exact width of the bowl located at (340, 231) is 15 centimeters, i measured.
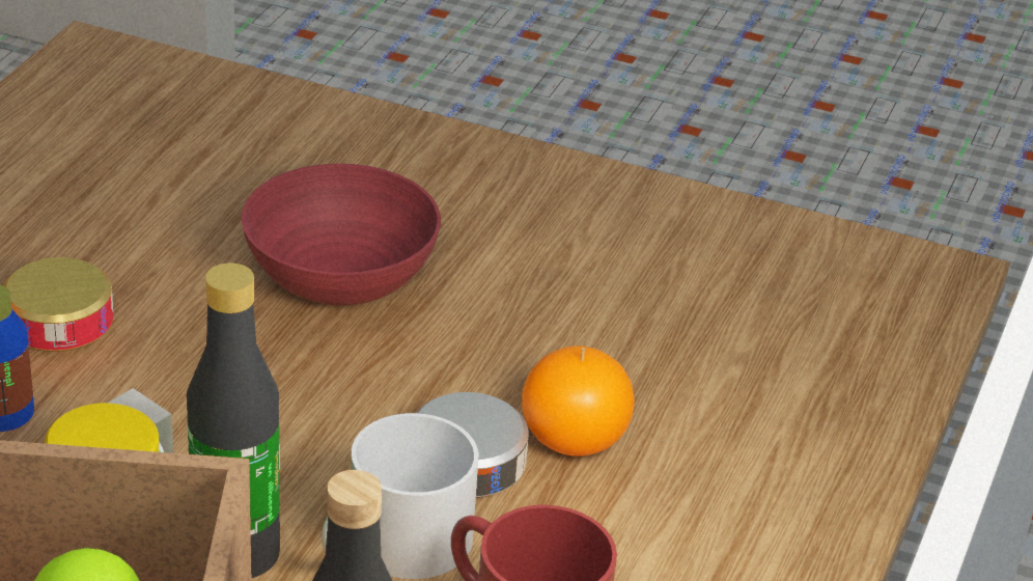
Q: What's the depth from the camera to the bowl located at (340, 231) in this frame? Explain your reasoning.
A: Physical span ≈ 15.0 cm (given)
Edge pixels: (245, 234), (437, 234)
Span in the image = 437 - 245 = 192 px
Focal length ≈ 2140 px
Depth = focal length · physical span / span in the image = 2140 · 15.0 / 192 = 167.2 cm
